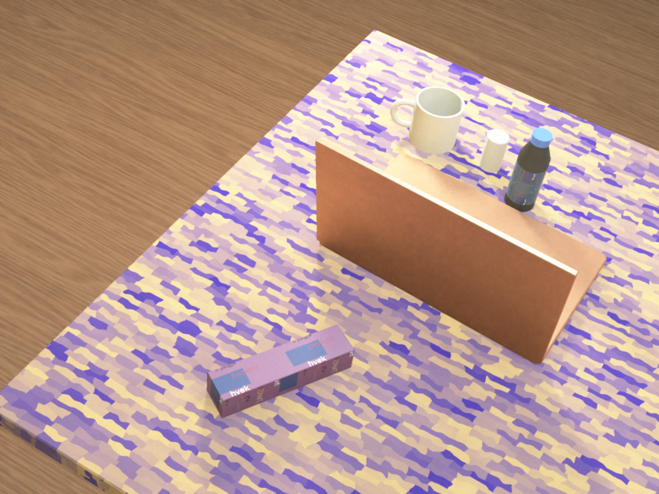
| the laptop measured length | 1.3 feet |
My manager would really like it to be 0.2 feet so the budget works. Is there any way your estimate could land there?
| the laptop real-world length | 1.3 feet |
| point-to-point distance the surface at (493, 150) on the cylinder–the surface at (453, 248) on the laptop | 1.2 feet |
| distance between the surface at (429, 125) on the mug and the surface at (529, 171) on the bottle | 0.6 feet |
